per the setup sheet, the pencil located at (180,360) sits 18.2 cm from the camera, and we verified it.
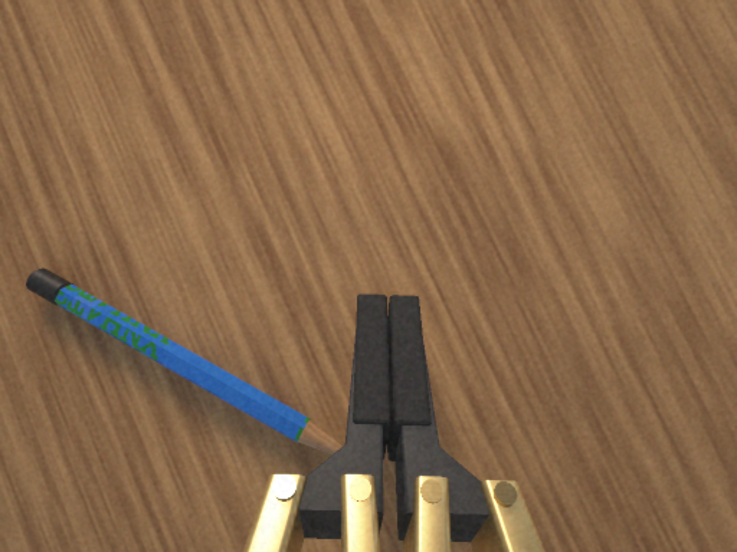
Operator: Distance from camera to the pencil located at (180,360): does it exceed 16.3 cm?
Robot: yes
